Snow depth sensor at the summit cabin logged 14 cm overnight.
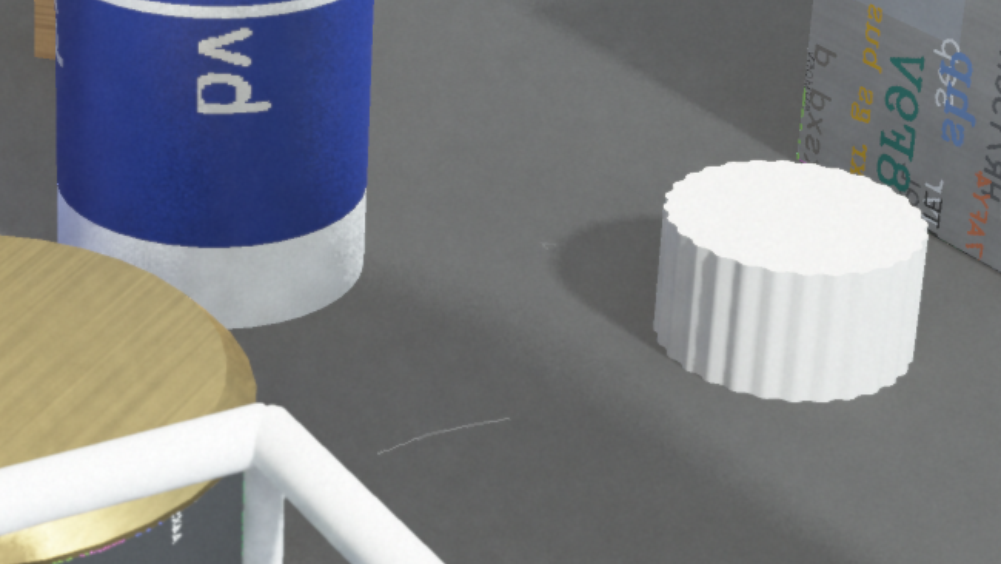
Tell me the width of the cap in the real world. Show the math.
Depth ≈ 40.9 cm
Edges: (659, 265), (919, 297)
Apparent size = √((919 - 659)² + (297 - 265)²) = 262 px
Focal length ≈ 2550 px
True size = depth × apparent size / focal length = 40.9 × 262 / 2550 = 4.2 cm
